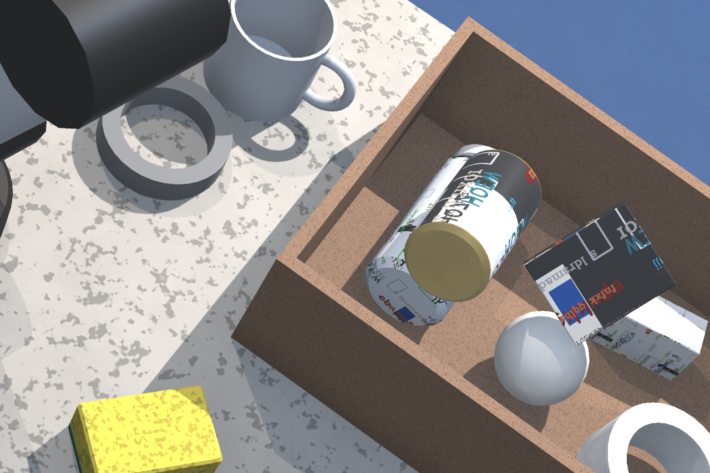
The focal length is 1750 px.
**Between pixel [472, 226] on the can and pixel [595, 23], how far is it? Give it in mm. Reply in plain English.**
~1407 millimeters

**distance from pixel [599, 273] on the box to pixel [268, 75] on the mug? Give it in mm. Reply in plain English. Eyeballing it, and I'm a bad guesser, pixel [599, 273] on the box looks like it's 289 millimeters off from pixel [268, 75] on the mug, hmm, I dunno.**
approx 304 millimeters

